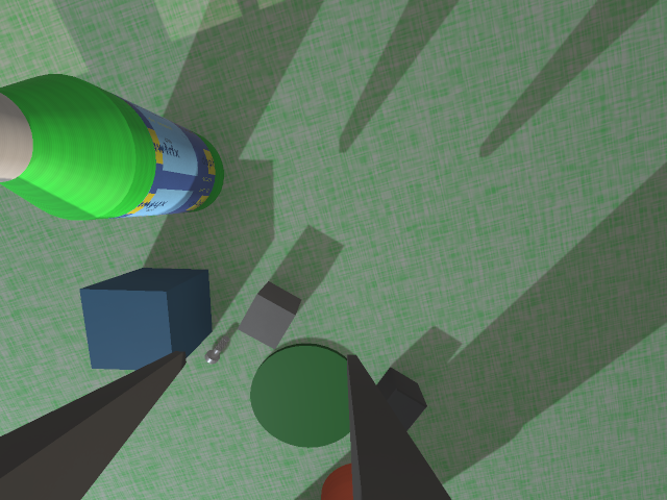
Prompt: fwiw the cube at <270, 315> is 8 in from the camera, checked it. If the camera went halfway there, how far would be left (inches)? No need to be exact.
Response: 4

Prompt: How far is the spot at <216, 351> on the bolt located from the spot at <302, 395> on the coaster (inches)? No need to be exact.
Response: 3

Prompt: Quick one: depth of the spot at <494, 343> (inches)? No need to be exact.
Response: 9

